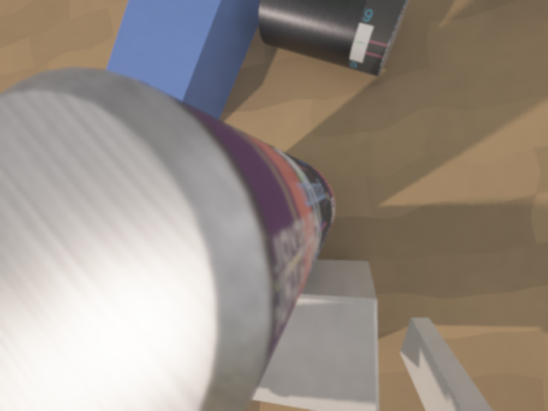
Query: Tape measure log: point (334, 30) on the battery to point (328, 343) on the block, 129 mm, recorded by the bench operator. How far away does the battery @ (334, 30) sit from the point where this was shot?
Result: 119 mm
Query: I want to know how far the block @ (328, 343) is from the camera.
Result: 104 mm
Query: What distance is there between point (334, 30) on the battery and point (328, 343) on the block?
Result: 129 mm
